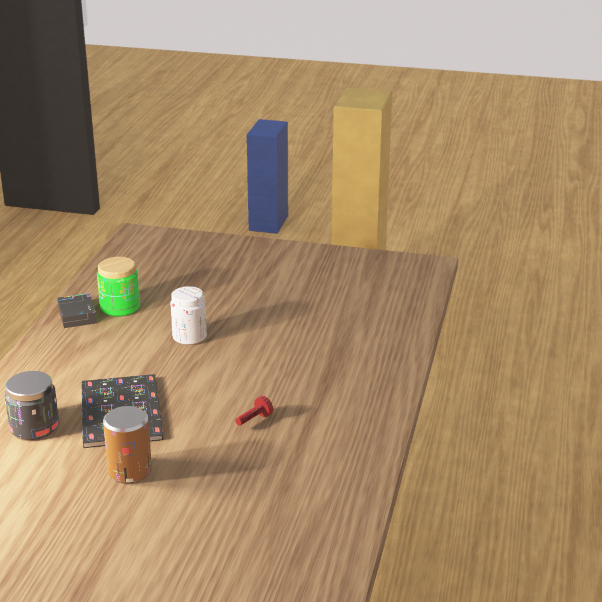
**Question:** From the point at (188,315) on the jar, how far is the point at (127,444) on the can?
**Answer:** 45cm

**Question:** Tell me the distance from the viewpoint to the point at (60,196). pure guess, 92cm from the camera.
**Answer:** 468cm

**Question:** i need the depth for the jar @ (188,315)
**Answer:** 229cm

